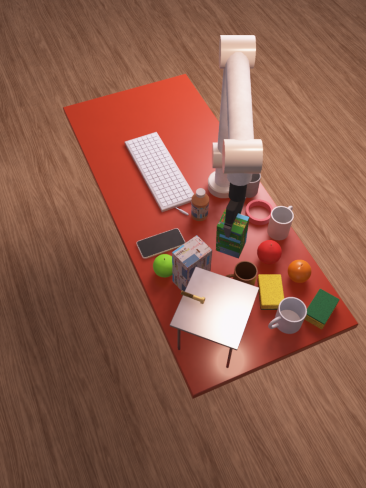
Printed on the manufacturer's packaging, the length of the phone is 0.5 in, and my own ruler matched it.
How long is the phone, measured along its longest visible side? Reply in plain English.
I think there's been a mix-up: it looks like 0.5 feet, not 0.5 in.

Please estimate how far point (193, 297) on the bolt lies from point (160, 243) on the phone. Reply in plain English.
They're about 1.2 feet apart.

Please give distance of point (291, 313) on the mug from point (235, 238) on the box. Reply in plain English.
About 1 foot, straight-line.

